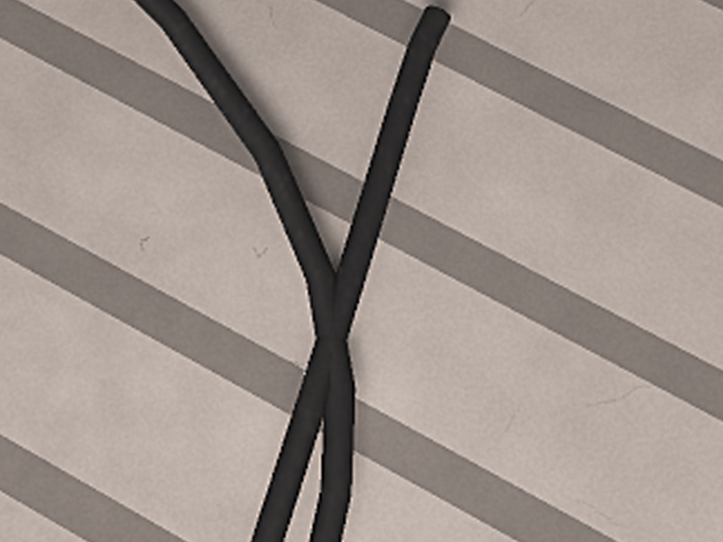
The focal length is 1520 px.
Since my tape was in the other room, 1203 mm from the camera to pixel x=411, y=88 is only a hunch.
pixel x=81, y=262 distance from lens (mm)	269
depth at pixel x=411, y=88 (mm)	282
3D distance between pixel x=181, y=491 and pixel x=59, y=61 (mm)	84
